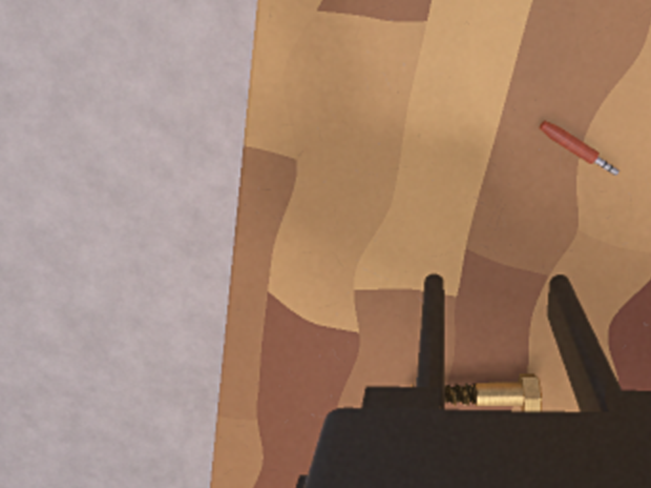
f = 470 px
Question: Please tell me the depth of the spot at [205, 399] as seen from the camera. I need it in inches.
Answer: 50.5 inches

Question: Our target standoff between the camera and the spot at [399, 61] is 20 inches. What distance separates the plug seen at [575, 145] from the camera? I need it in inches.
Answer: 7.5 inches

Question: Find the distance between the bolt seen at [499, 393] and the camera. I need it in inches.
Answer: 9.9 inches

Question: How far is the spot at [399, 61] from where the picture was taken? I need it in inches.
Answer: 7.8 inches

